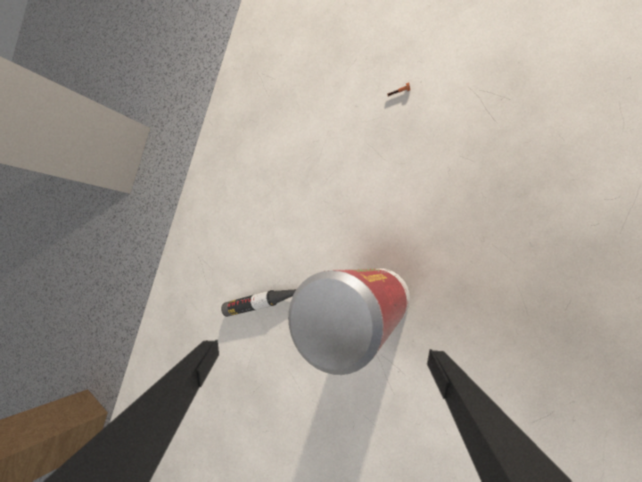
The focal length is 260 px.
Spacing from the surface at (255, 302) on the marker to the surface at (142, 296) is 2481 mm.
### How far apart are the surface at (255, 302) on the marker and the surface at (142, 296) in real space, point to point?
Straight line: 2481 mm.

